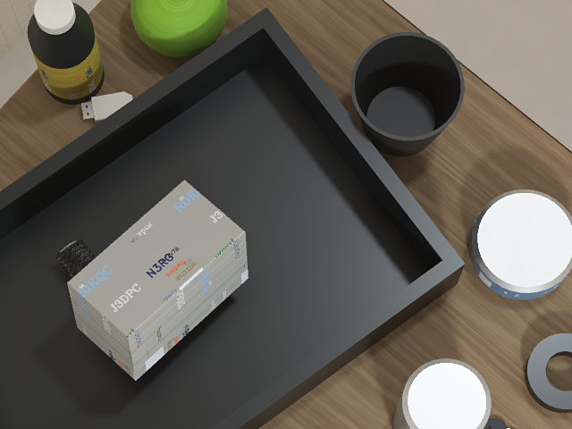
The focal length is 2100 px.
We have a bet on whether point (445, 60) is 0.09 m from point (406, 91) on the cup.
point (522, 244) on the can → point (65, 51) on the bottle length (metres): 0.39
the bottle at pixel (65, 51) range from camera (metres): 1.61
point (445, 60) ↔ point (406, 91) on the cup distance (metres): 0.08
